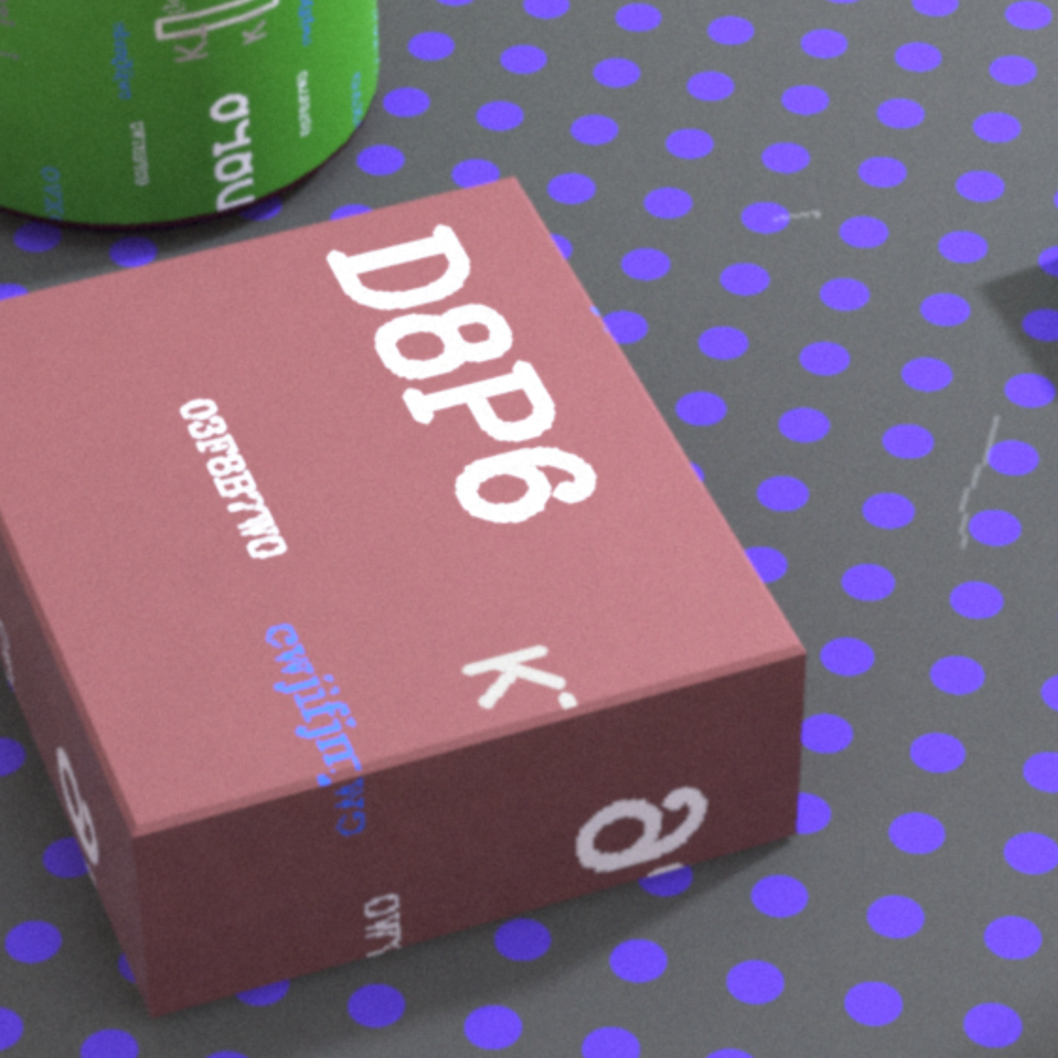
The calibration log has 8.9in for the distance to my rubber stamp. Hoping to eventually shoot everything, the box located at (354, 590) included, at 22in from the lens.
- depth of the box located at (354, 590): 18.7in
